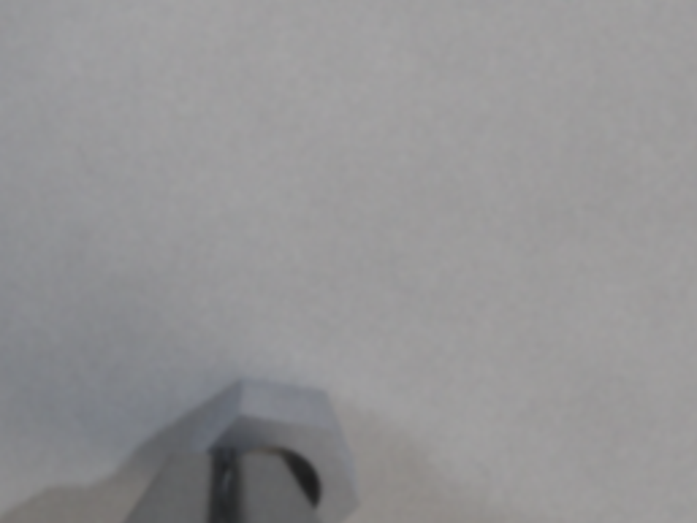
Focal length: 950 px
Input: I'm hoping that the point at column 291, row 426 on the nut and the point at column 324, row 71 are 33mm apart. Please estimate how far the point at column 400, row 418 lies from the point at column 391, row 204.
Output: About 30mm
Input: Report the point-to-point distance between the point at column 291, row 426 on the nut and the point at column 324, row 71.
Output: About 43mm
